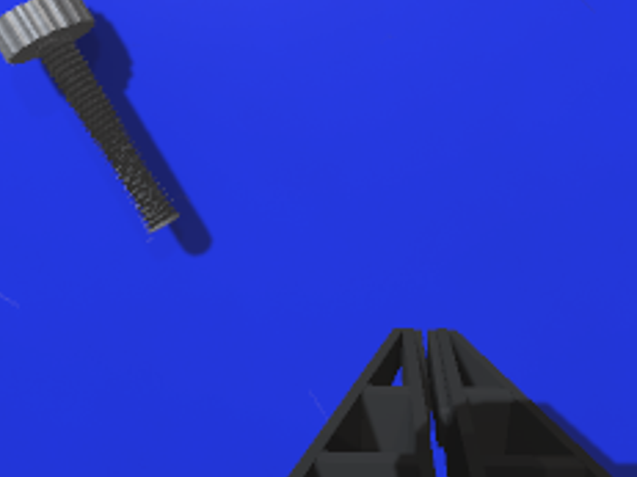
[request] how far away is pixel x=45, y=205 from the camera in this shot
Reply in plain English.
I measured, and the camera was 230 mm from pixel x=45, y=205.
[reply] The stated value is 230 mm.
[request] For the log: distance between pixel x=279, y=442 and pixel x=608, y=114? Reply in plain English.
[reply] I get 153 mm.
